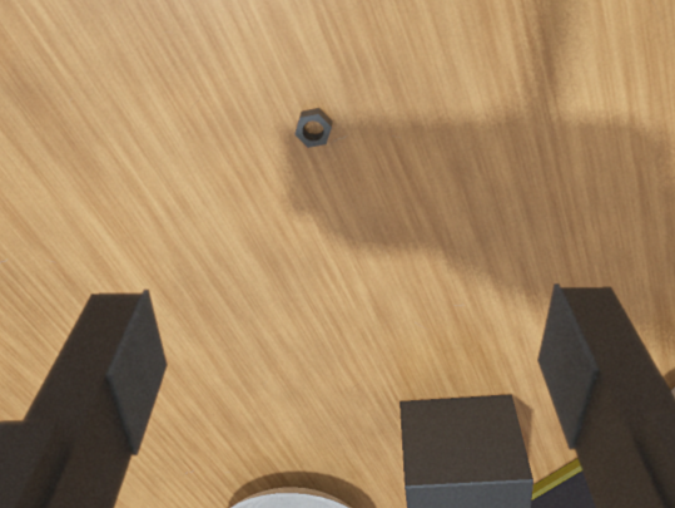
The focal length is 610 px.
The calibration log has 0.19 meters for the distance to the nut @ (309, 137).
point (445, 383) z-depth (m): 0.256
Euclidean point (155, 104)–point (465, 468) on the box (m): 0.169
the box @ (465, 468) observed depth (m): 0.233
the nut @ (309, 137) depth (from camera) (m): 0.19
